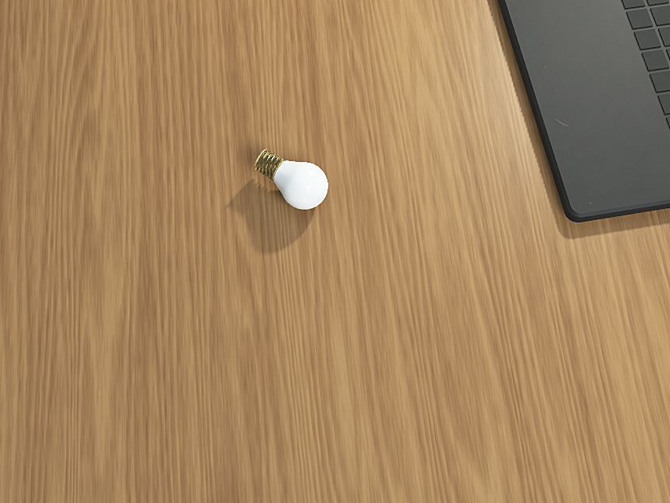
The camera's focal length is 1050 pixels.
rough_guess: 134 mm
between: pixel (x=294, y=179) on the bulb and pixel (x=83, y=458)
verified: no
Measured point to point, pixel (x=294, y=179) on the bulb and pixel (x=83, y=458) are 224 mm apart.
